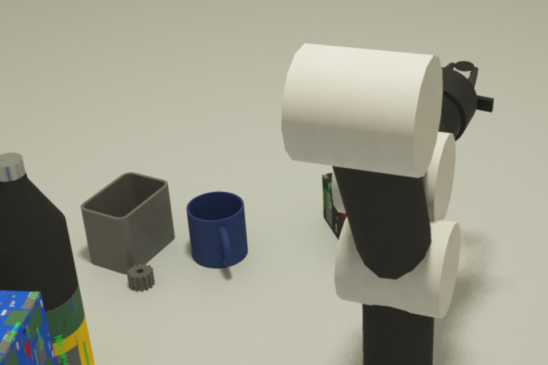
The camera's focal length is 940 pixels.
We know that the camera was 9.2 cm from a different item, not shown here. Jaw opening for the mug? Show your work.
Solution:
Distance from the camera ≈ 126.5 cm
Edge pixels: (189, 232), (245, 227)
Apparent span = sqrt((245 - 189)^2 + (232 - 227)^2) = 56 px
Real span = distance from the camera * apparent span / focal length = 126.5 * 56 / 940 = 7.5 cm
